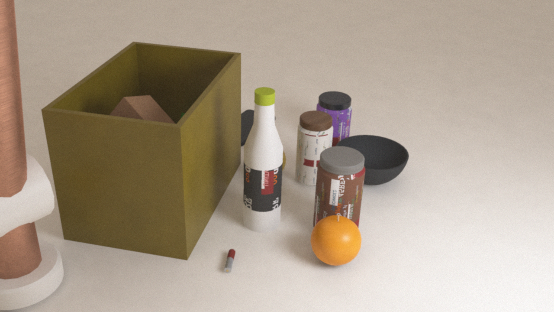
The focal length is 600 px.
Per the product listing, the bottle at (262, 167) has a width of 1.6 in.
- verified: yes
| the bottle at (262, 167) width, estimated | 1.6 in |
